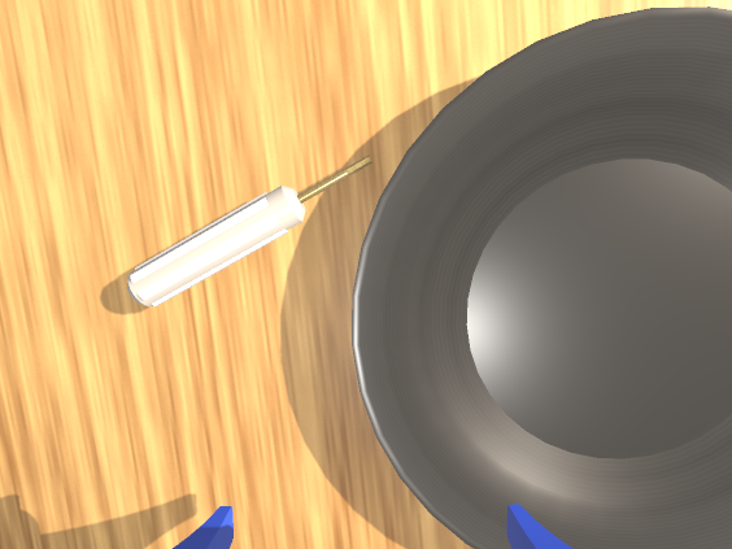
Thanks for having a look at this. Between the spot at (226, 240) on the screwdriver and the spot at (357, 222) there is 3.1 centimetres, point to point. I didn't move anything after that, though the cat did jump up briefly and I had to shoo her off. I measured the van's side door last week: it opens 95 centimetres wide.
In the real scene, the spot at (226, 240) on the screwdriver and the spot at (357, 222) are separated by 3.1 centimetres, point to point.
